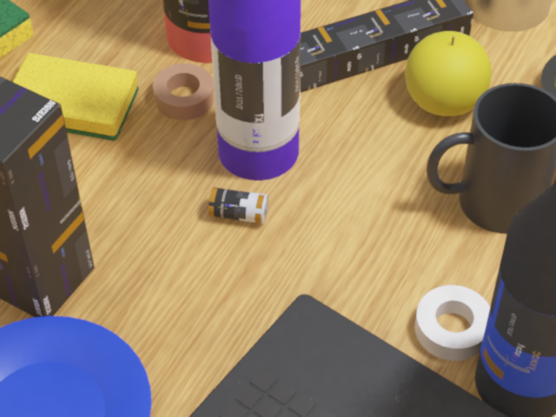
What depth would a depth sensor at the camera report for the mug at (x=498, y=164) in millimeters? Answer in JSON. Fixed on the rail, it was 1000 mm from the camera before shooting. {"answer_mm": 1000}
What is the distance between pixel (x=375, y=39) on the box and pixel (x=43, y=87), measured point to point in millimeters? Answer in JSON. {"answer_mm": 316}
